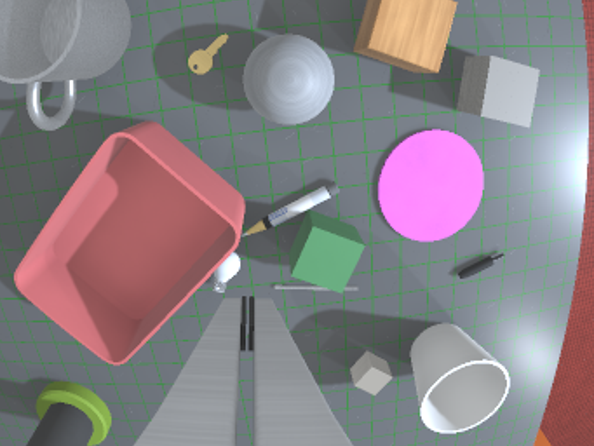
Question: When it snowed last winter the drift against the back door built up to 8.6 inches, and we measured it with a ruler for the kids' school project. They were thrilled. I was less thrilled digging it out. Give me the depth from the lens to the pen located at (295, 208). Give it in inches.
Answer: 14.5

